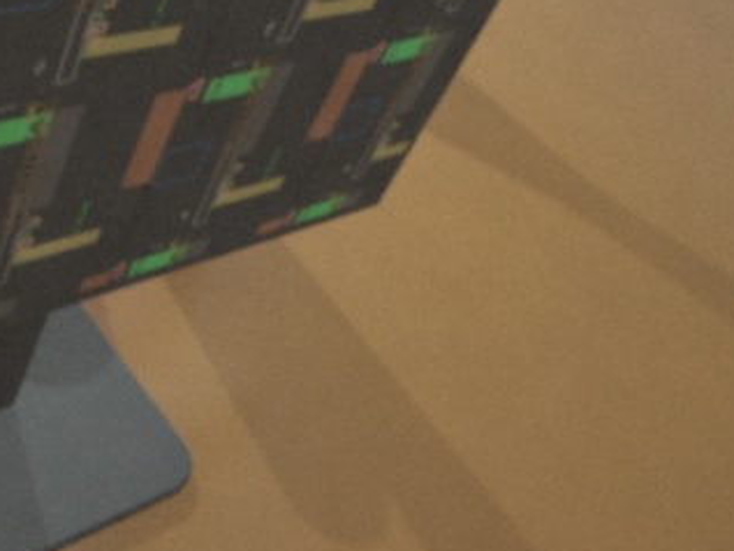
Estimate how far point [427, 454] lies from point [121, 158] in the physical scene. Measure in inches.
13.9
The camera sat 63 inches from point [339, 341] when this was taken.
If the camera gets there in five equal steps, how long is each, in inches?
12.6
